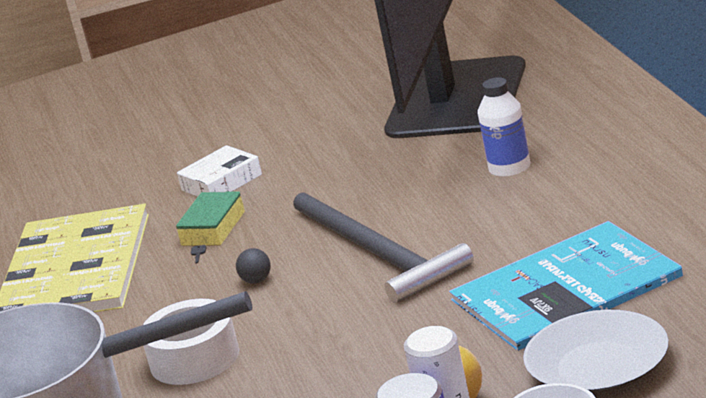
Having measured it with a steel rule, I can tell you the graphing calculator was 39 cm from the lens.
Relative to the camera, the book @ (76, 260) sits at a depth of 255 cm.
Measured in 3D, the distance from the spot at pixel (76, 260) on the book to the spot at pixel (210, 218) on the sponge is 18 cm.
